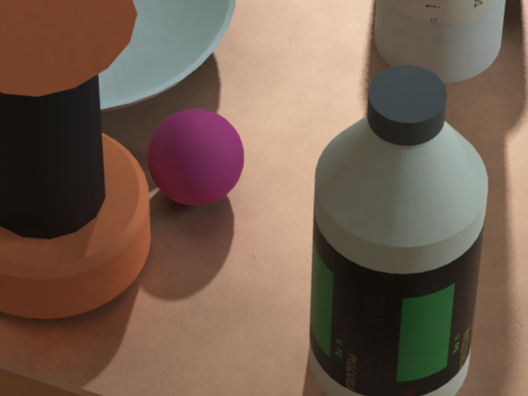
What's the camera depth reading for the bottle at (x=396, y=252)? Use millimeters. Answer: 1039 mm
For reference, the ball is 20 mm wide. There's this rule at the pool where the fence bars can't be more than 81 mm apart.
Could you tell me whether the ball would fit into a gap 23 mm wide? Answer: yes
